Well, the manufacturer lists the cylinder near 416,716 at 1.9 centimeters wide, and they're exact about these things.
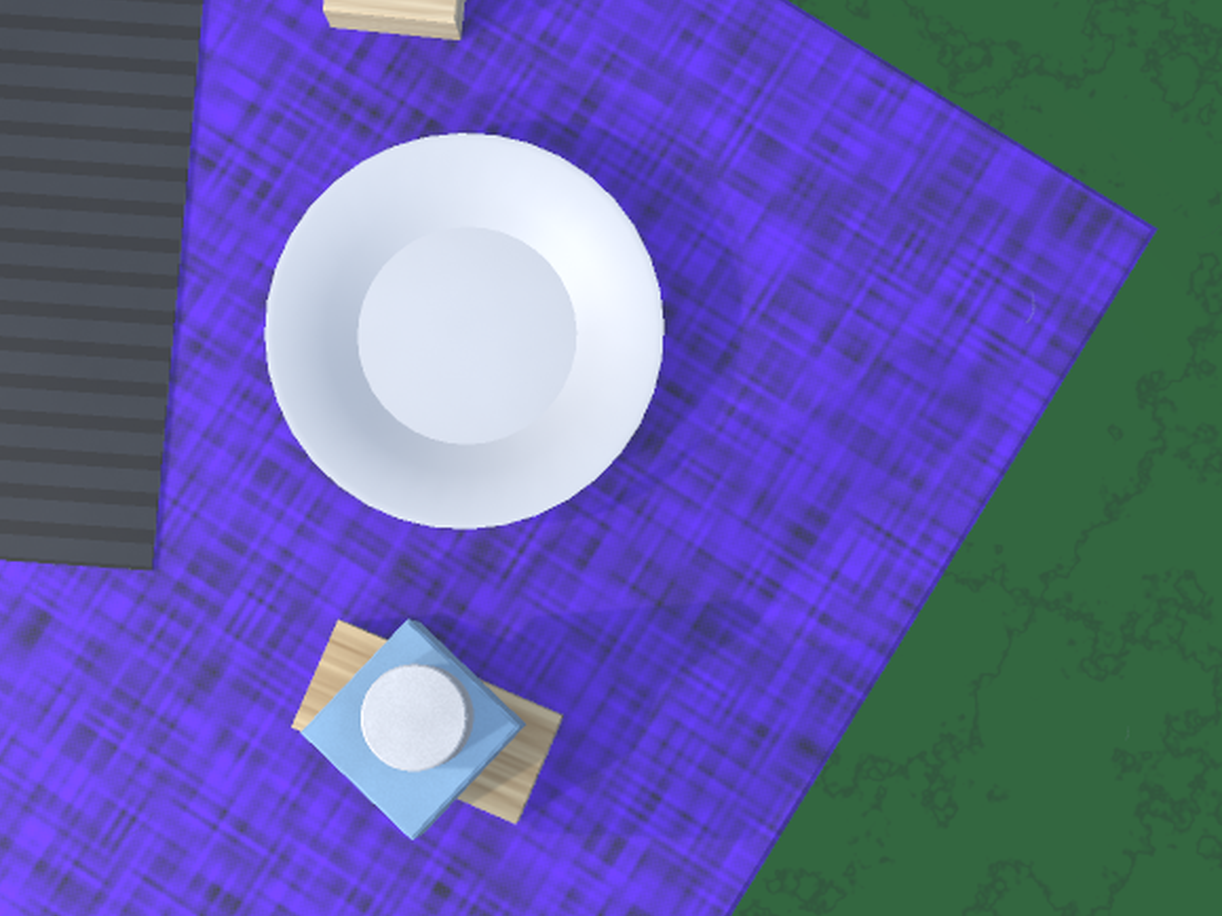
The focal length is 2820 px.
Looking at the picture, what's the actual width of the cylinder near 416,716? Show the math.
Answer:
Real size = 1.9 cm (as stated)
So the width is 1.9 cm.
